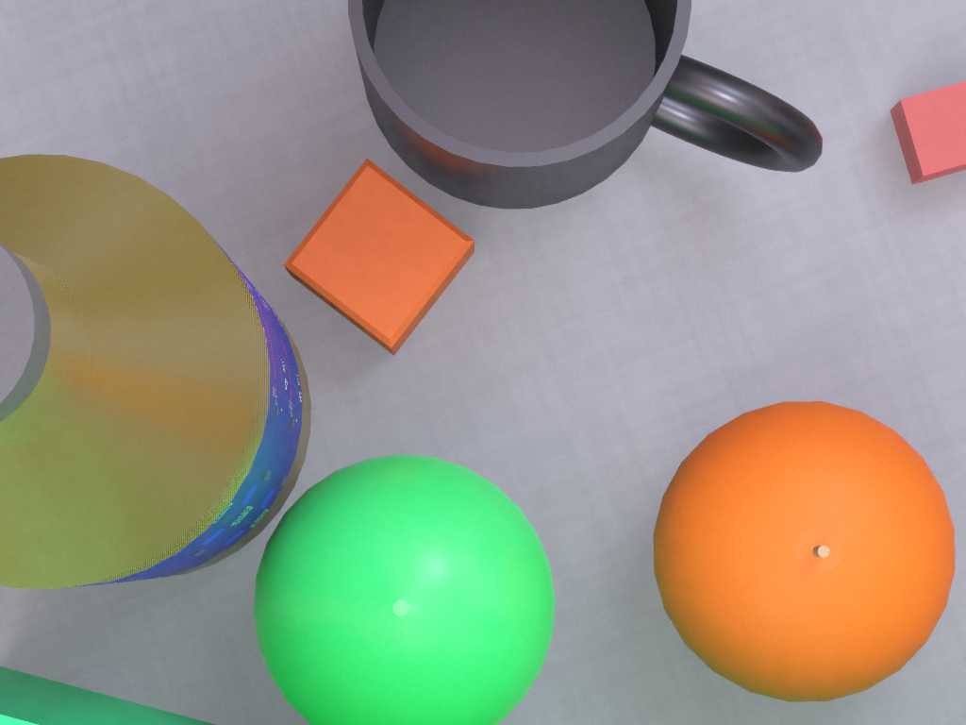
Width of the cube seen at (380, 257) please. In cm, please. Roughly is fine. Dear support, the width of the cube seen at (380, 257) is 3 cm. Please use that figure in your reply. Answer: 3 cm.
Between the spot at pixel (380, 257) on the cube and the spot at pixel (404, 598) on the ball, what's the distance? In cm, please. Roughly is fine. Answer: 8 cm.
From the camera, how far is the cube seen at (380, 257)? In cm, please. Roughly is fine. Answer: 67 cm.
